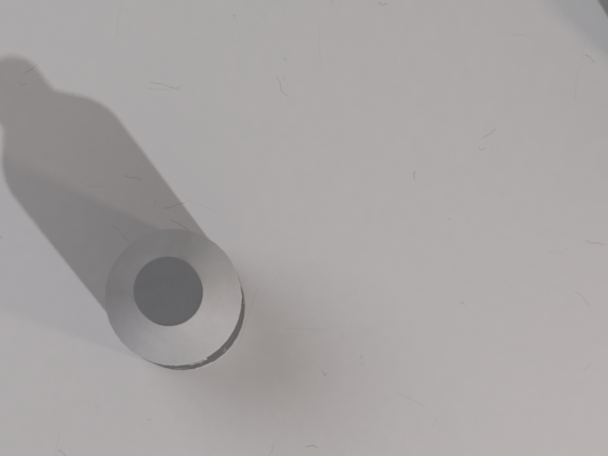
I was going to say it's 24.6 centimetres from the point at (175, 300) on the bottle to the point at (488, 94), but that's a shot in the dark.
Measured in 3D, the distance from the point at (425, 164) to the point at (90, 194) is 17.1 centimetres.
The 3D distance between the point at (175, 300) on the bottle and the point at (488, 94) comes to 23.4 centimetres.
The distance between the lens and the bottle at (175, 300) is 89.7 centimetres.
